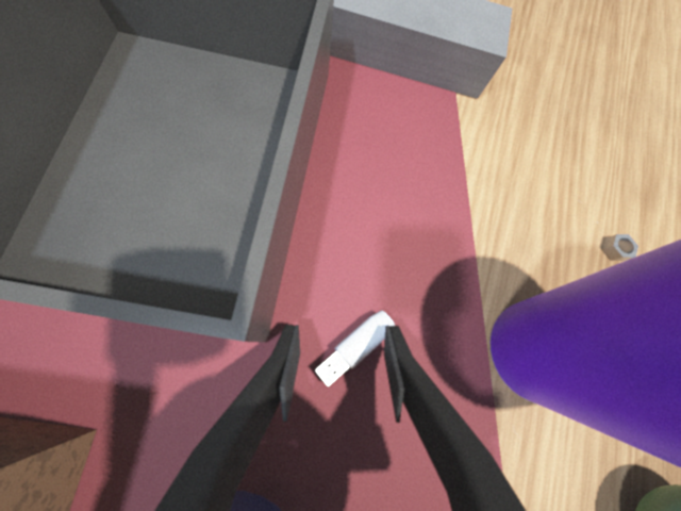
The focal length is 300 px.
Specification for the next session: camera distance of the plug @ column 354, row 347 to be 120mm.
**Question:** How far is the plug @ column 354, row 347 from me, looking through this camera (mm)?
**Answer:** 126mm

